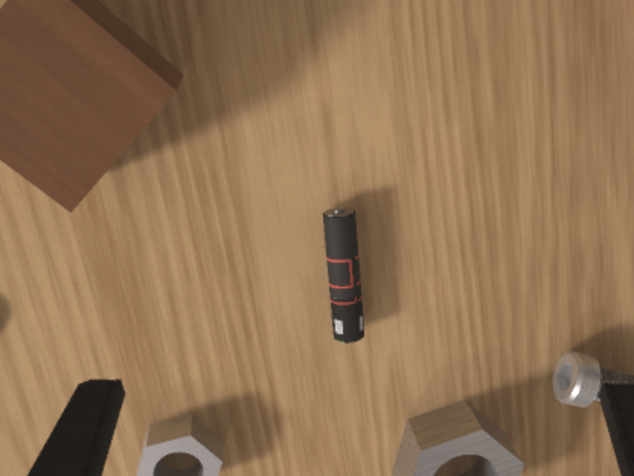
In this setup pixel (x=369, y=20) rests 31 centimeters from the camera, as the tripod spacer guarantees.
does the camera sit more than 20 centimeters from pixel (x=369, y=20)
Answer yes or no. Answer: yes
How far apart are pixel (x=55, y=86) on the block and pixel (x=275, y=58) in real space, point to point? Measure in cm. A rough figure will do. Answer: It comes to 9 centimeters.
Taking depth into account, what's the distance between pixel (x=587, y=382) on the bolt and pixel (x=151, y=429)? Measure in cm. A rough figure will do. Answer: I get 20 centimeters.
